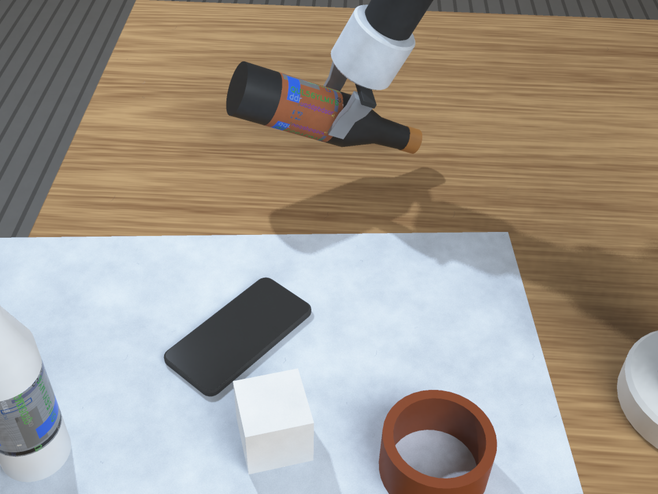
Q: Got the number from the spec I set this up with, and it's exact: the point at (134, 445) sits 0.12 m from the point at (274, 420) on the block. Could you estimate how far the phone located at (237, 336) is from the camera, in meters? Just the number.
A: 0.691
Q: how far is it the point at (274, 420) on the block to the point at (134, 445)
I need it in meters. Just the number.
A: 0.12
